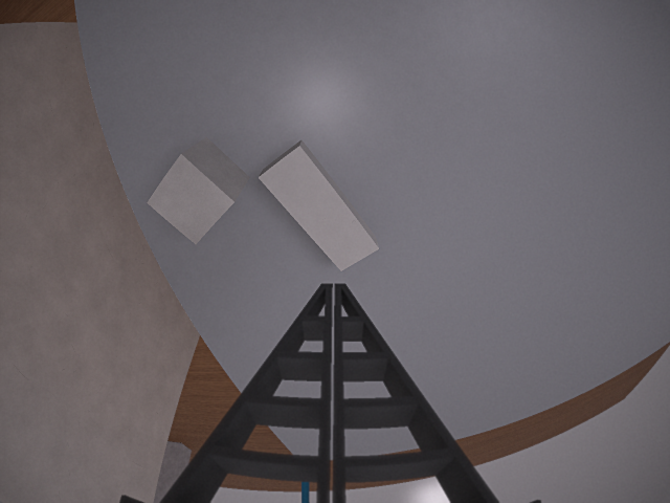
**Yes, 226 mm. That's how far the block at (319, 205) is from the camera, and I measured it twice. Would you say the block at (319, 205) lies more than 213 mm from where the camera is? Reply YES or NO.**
YES

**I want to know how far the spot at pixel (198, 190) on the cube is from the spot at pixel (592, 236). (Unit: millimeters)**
~424 mm

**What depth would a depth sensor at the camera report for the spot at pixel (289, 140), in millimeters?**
~216 mm

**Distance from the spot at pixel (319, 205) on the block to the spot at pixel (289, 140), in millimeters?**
~56 mm

